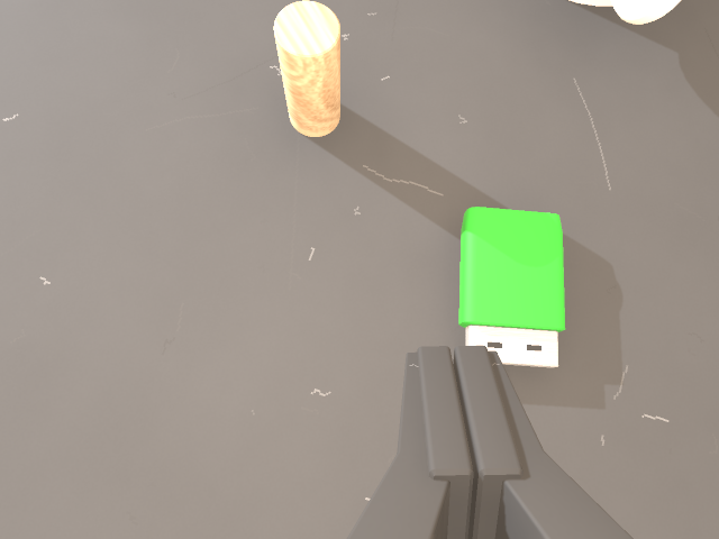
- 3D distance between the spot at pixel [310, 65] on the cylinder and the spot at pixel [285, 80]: 16 millimetres.
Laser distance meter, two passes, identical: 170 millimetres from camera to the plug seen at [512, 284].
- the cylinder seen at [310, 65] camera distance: 151 millimetres.
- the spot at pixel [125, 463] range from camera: 164 millimetres.
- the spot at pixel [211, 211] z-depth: 185 millimetres.
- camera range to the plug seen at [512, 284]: 170 millimetres.
